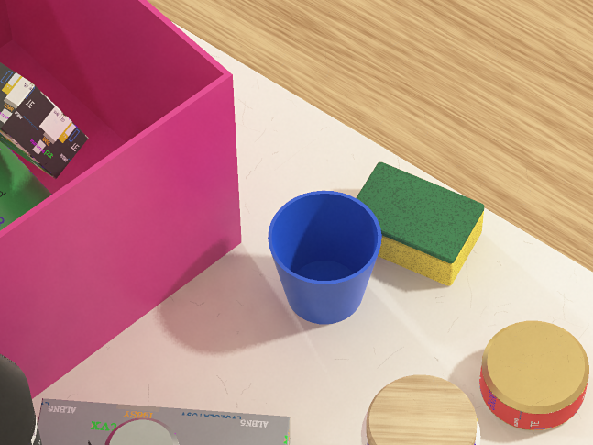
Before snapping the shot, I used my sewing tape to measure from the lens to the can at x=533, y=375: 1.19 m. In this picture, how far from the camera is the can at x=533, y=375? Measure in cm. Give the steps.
Distance ~ 119.0 cm (as stated)
Answer: 119.0 cm
